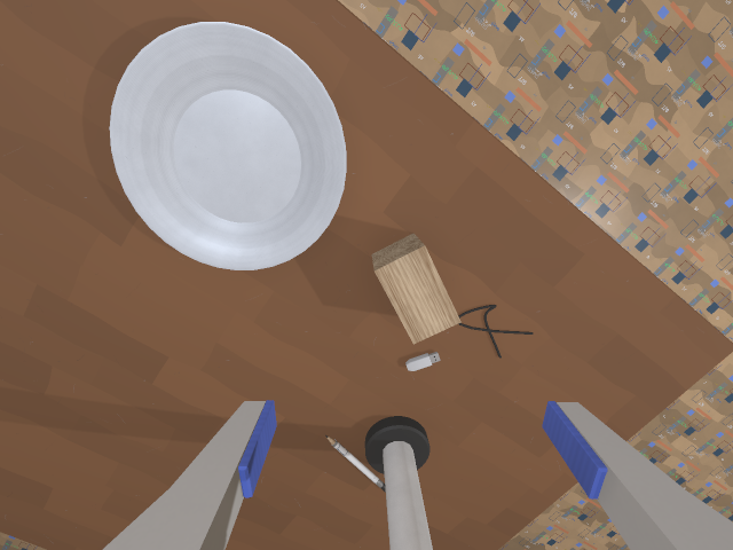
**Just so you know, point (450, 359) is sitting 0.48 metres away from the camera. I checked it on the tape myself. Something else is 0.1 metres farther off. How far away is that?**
0.58 metres

